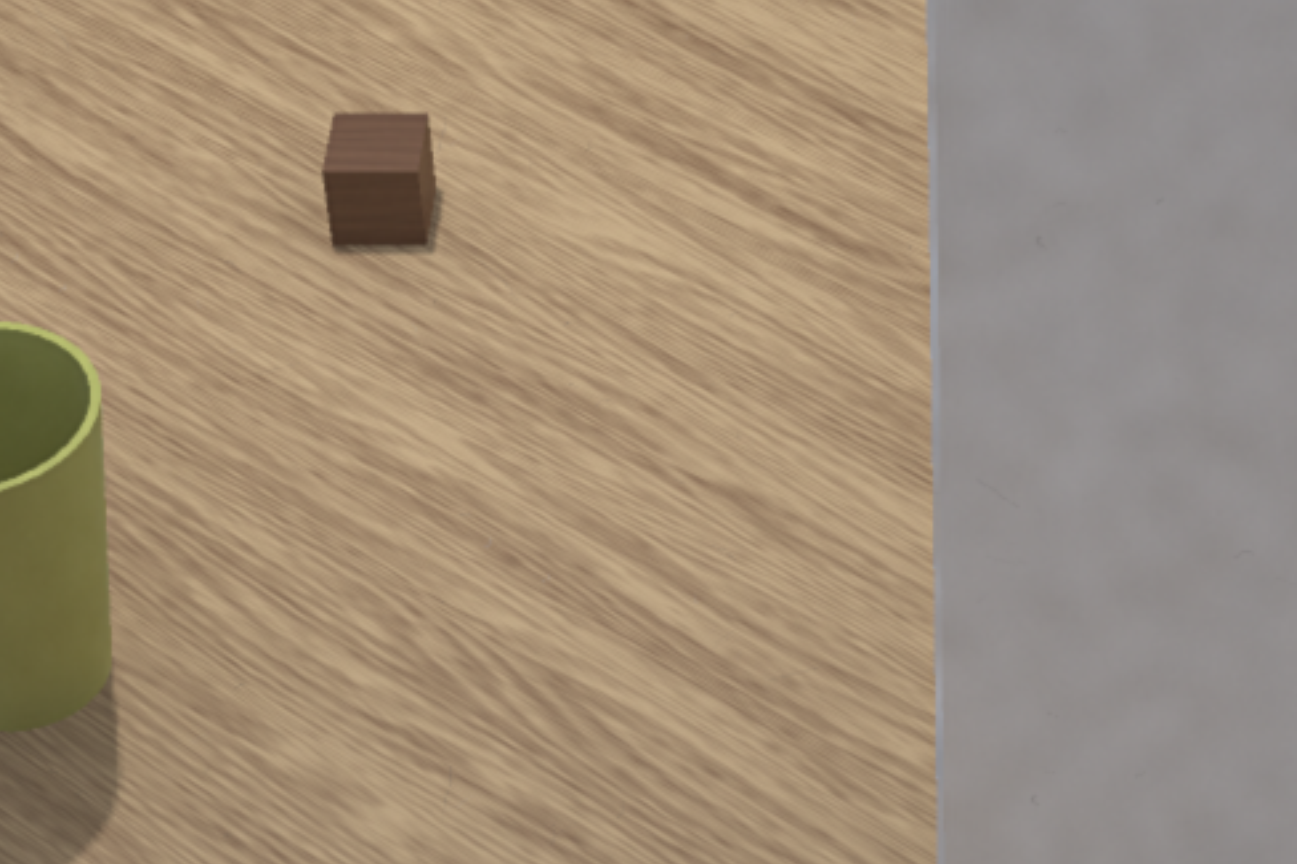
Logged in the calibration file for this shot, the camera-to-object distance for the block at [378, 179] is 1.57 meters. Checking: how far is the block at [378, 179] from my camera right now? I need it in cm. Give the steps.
Depth ~ 157.0 cm (your figure)
So the depth is 157.0 cm.
